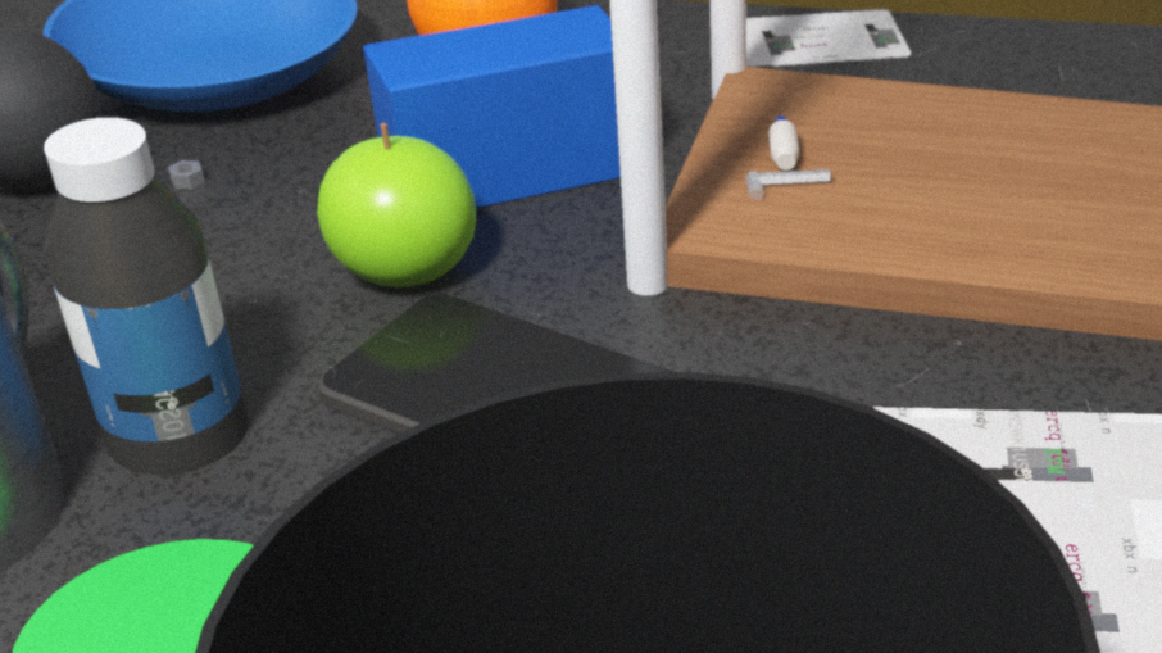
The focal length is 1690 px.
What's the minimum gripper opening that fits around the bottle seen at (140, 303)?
4.8 cm
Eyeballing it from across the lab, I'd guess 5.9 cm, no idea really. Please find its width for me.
4.8 cm
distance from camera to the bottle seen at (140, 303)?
54.8 cm
